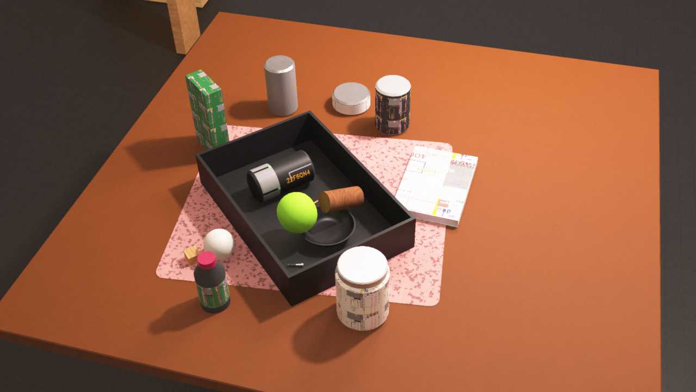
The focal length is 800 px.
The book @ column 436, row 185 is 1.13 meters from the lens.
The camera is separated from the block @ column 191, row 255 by 1.04 meters.
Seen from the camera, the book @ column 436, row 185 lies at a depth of 1.13 meters.
